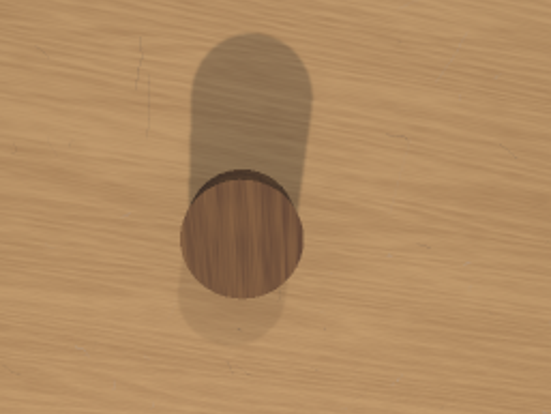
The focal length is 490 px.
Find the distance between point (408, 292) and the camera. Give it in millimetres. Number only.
227
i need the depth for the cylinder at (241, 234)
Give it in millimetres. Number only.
186
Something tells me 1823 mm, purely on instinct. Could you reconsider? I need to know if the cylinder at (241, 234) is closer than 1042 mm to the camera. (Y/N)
Y
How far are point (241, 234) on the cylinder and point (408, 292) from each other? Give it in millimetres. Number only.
91
